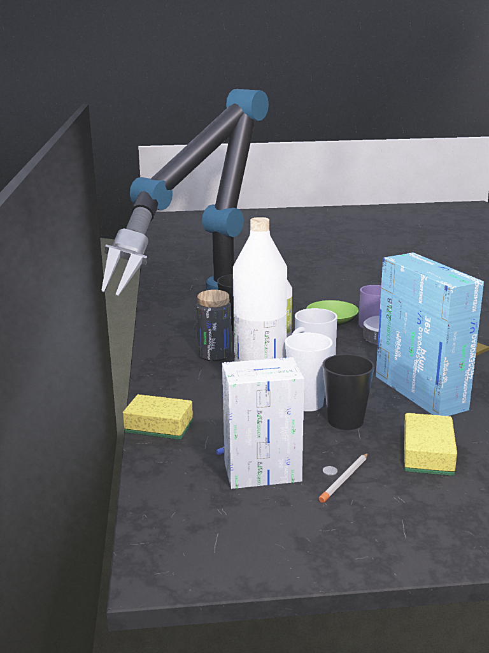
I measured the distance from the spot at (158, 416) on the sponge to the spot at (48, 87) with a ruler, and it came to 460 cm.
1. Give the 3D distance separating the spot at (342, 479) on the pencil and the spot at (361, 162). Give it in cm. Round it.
172
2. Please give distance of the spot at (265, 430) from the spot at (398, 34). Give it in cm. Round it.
368
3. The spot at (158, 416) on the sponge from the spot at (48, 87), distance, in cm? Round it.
460
